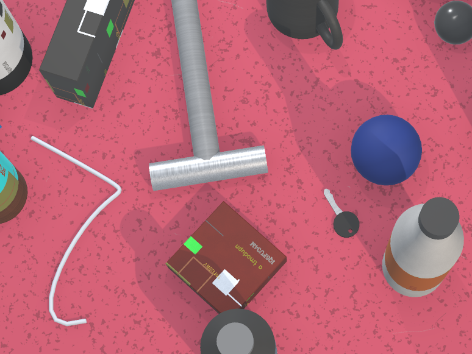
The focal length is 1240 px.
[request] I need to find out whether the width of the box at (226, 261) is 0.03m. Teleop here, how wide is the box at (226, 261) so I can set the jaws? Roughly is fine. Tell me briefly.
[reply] About 0.08m.
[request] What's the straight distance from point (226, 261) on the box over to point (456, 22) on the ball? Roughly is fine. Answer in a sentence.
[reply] I'd say 0.32m.
